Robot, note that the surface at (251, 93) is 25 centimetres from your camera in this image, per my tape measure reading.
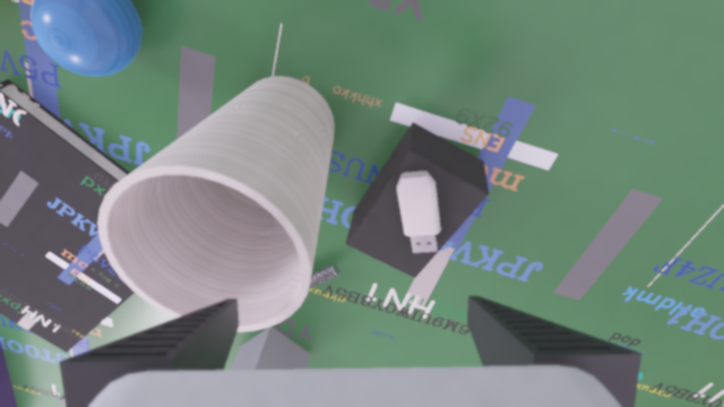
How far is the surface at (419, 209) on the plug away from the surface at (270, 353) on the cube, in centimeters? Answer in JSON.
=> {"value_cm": 21.2}
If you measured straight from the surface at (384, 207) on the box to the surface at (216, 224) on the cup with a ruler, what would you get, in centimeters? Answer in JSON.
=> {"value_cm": 9.5}
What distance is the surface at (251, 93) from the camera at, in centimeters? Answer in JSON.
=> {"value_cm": 25}
